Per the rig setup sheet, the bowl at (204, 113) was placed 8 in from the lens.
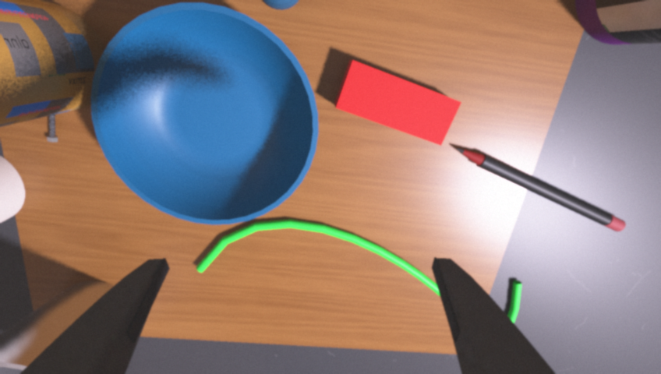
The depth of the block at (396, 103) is 7.8 in.
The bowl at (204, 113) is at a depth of 8 in.
